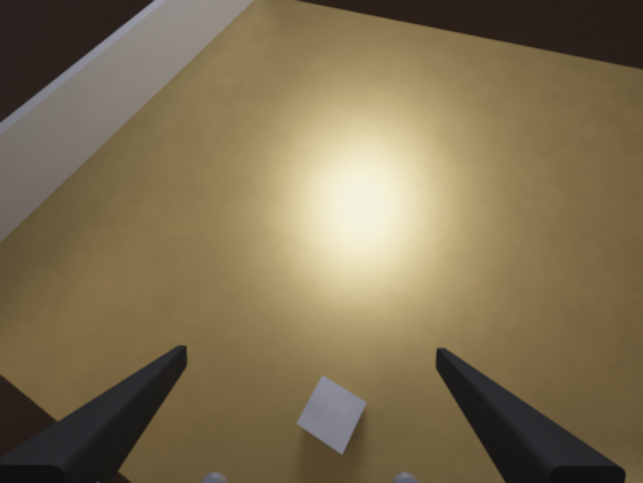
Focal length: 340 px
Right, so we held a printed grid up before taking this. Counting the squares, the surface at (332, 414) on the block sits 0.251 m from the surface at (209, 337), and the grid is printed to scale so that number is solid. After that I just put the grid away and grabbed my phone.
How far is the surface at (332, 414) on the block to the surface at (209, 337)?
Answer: 0.251 m
